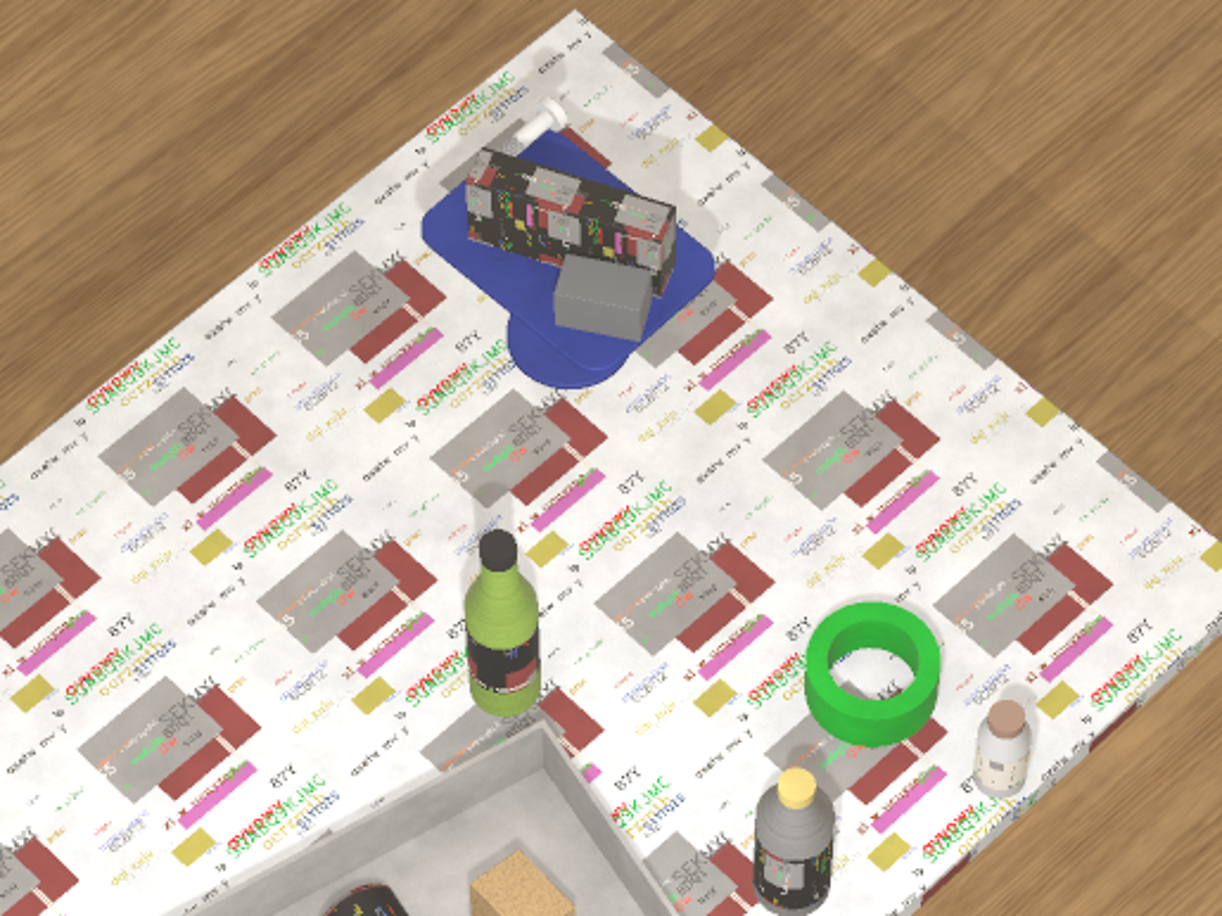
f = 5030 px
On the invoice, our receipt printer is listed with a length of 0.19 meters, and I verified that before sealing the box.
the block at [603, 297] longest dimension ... 0.08 meters
